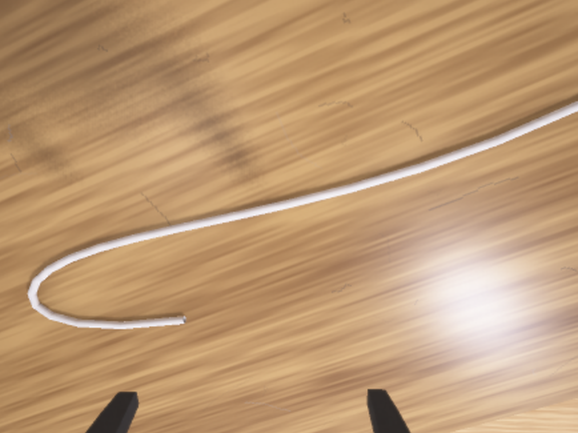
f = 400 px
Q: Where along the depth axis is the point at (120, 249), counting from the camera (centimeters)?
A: Estimated at 16 centimeters.
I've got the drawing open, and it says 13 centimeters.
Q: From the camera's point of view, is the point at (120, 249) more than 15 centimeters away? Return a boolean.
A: false
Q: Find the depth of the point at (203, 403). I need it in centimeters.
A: 15 centimeters from the camera.
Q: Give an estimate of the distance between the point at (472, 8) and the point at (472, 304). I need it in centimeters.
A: I get 9 centimeters.
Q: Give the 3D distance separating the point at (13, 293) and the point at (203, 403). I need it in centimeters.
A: It comes to 8 centimeters.
